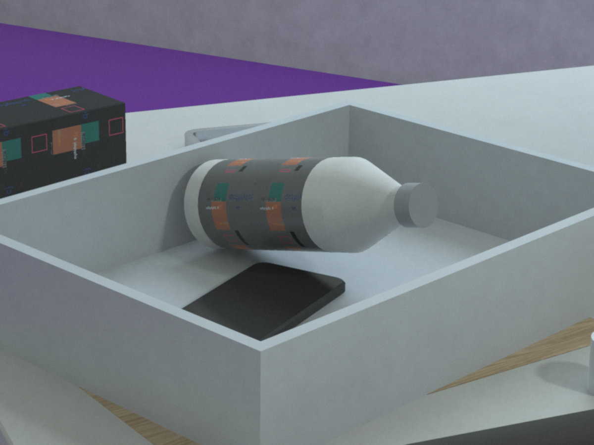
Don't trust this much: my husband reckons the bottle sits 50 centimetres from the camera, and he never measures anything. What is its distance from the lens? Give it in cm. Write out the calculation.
True size ~ 6.5 cm
Opposite edges: (311, 157), (311, 251)
Apparent size = 251 - 157 = 94 px
Focal length ~ 1750 px
Depth = focal length * true size / apparent size = 1750 * 6.5 / 94 = 121.0 cm
